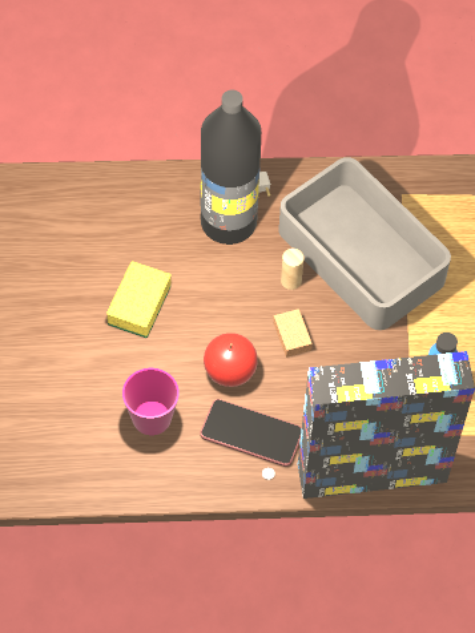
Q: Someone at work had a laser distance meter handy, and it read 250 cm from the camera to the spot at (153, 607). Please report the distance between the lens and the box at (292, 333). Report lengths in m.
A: The depth is 2.13m.
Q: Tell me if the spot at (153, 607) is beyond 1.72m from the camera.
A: yep
